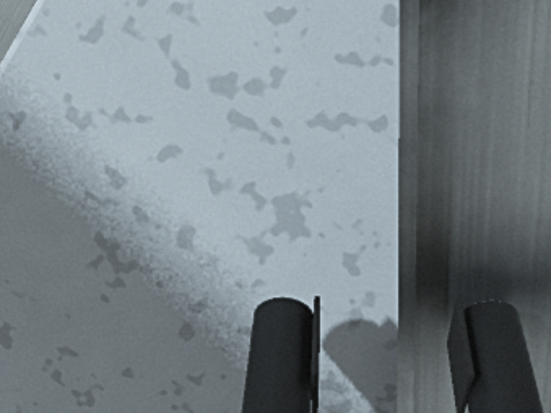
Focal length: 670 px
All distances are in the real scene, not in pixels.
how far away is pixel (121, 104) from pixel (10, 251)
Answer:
That's roughly 4.2 cm.
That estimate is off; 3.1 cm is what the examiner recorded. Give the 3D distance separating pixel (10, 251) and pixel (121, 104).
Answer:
No need to estimate: it's 3.1 cm.
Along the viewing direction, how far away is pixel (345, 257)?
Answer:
The camera is 9.8 cm from pixel (345, 257).
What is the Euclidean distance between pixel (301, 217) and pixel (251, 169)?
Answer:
I get 1 cm.
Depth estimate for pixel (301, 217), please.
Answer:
The depth is 9.7 cm.
